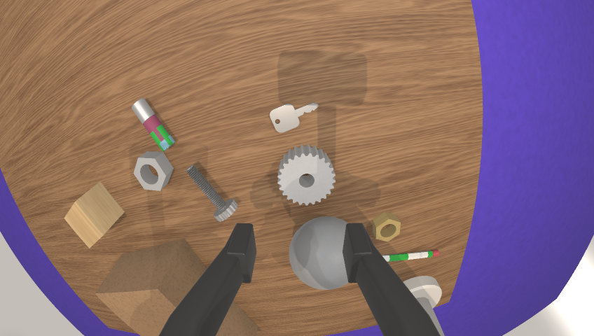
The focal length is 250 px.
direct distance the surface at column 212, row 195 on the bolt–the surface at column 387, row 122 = 6 inches
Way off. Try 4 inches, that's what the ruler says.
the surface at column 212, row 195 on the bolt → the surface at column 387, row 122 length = 4 inches
